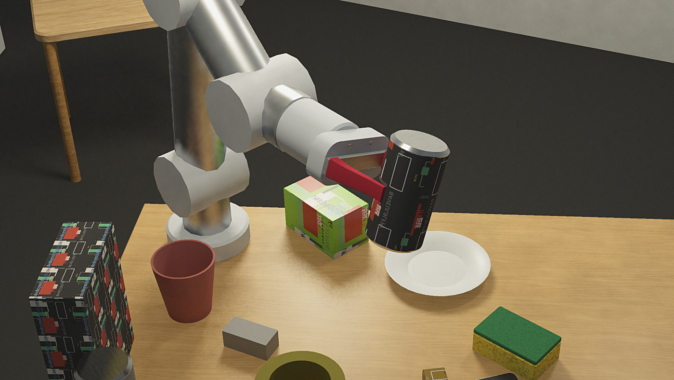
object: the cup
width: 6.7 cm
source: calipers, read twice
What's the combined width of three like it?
20.1 cm
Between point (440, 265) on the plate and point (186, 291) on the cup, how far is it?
32.7 cm
